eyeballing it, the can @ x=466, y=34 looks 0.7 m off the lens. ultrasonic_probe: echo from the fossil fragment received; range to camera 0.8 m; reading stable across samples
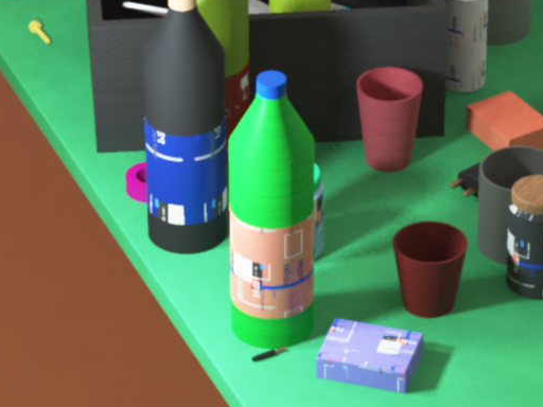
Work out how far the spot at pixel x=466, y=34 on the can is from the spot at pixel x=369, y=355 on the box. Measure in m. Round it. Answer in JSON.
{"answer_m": 0.6}
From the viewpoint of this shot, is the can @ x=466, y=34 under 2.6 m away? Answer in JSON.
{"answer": false}
